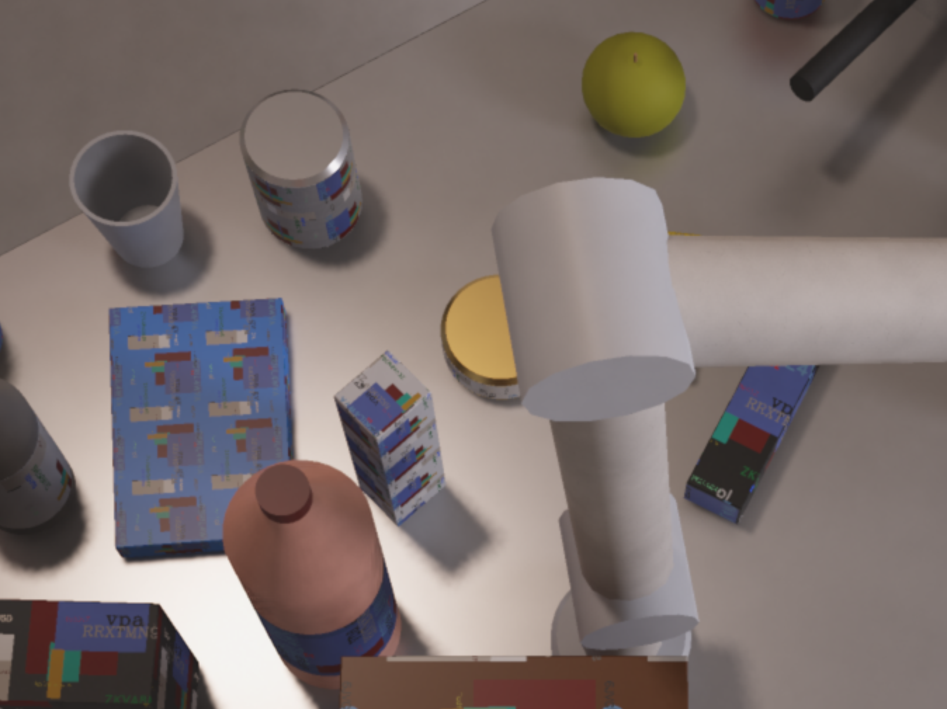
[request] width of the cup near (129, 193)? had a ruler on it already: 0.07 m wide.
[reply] 0.07 m, going by the figure you gave.
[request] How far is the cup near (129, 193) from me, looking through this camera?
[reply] 1.18 m from the camera.
